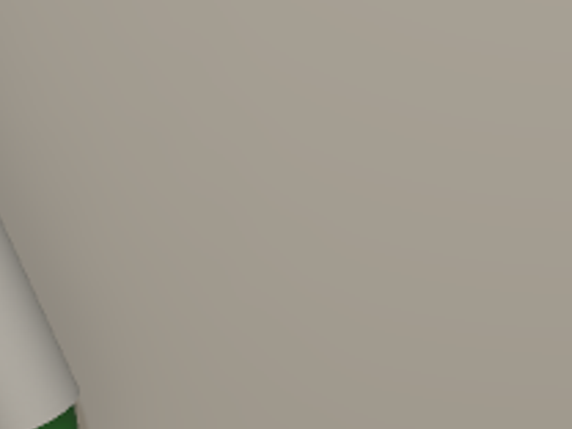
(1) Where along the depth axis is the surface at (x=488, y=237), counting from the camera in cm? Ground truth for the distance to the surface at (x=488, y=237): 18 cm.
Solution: 18 cm
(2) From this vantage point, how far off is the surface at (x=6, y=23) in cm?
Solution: 18.3 cm
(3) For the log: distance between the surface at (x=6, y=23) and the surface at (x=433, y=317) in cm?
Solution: 8.1 cm
